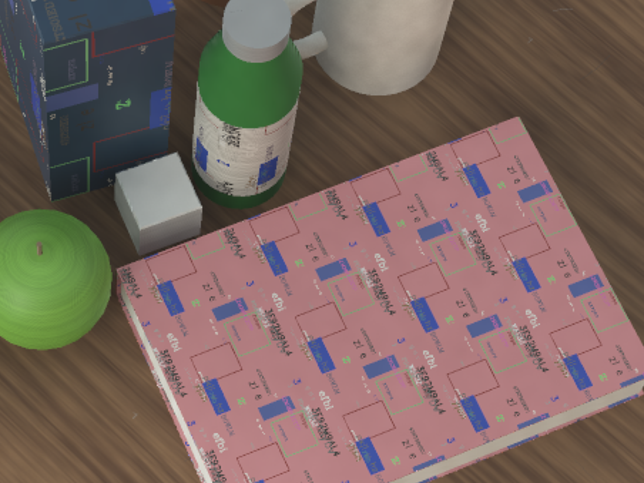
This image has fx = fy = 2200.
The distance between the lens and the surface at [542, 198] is 1.081 m.
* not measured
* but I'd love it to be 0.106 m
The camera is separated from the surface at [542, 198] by 1.081 m.
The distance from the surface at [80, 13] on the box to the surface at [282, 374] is 0.199 m.
